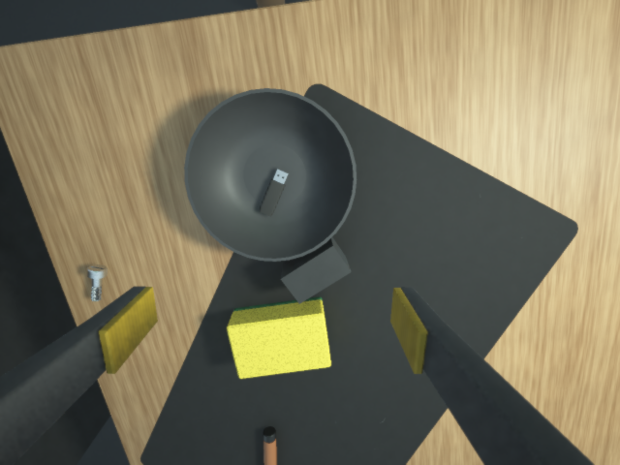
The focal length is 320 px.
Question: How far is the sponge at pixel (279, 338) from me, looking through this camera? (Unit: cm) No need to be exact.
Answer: approximately 35 cm

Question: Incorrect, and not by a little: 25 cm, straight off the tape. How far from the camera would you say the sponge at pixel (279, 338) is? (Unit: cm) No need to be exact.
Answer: 25 cm

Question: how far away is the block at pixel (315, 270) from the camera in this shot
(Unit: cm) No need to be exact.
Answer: approximately 23 cm

